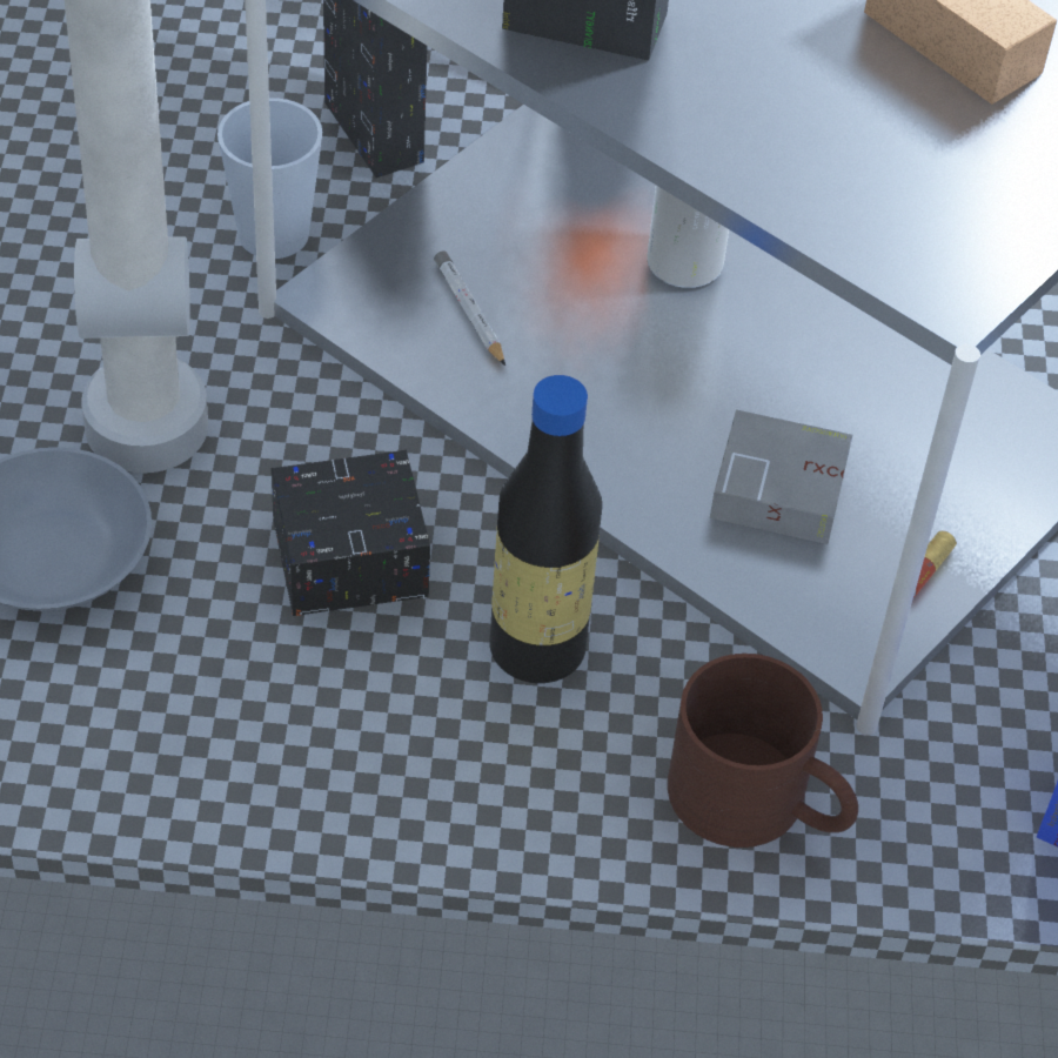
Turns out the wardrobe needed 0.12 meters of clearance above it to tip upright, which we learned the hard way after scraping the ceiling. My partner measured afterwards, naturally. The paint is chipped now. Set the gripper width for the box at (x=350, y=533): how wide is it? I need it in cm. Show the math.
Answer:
Distance from the camera ≈ 157.4 cm
Edges: (277, 542), (424, 521)
Span in the image = sqrt((424 - 277)^2 + (542 - 521)^2) = 148 px
Focal length ≈ 2560 px
Actual span = distance from the camera * span in the image / focal length = 157.4 * 148 / 2560 = 9.1 cm
